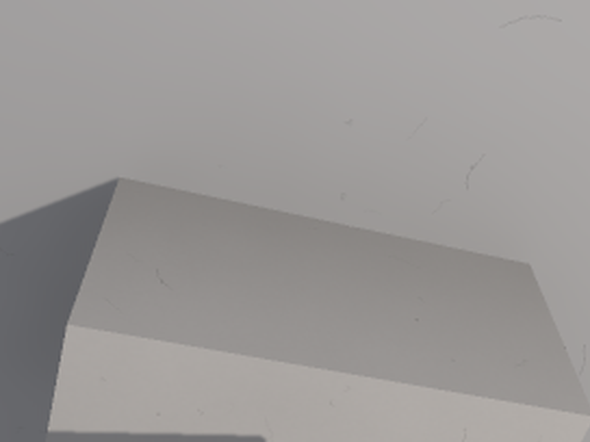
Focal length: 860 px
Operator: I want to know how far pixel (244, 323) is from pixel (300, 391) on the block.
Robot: 1.2 cm
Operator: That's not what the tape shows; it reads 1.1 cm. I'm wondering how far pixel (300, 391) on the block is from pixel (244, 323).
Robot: 1.1 cm
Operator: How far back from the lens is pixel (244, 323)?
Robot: 11.2 cm
